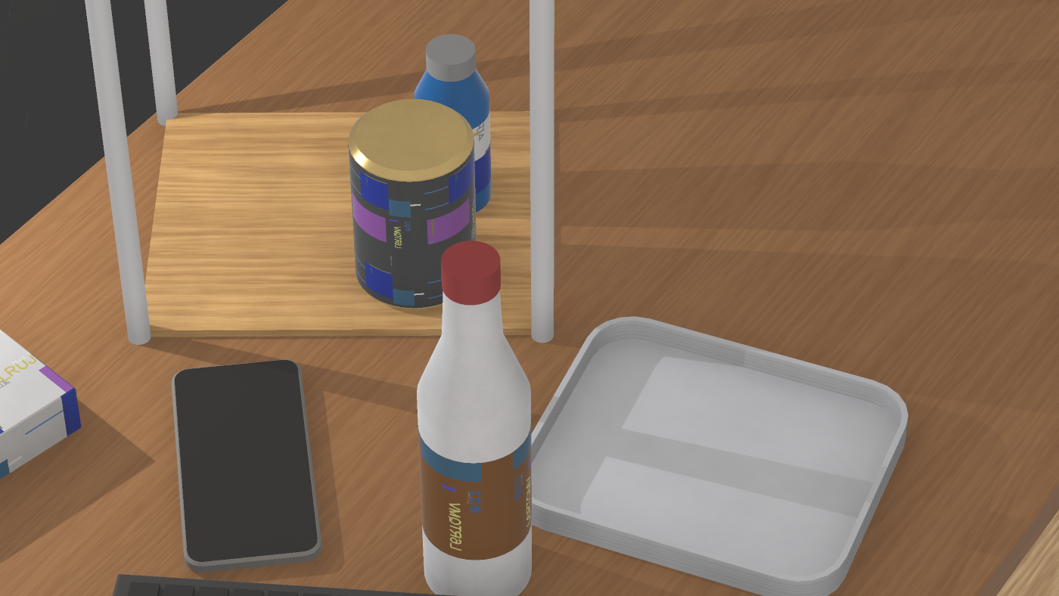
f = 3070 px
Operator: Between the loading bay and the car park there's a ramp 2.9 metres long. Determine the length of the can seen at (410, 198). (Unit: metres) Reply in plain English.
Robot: I make the can seen at (410, 198) about 0.13 metres.
